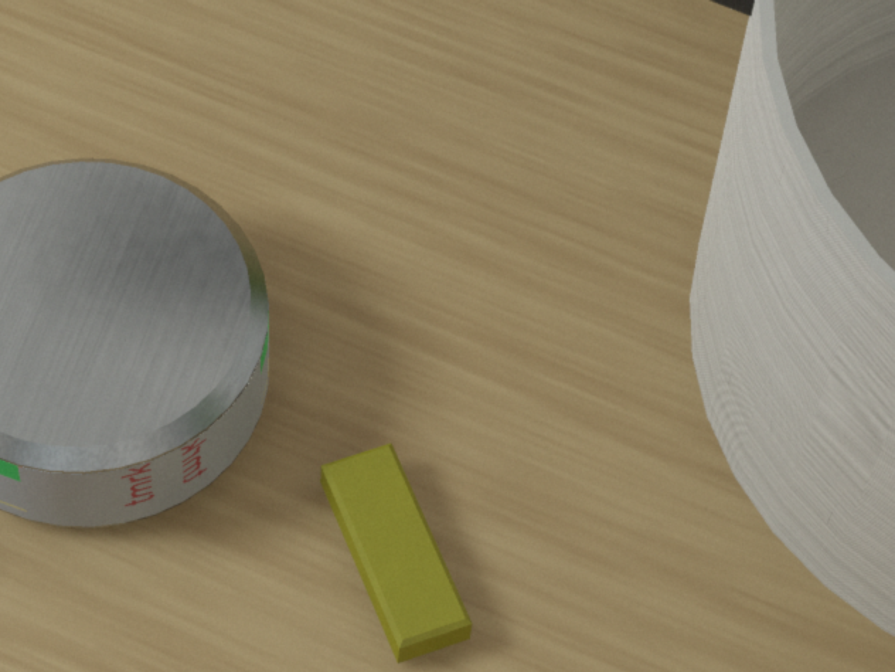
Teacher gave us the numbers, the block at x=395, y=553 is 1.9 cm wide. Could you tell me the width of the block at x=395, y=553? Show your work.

Actual span = 1.9 cm, as given
No estimate is needed, so the answer is 1.9 cm.
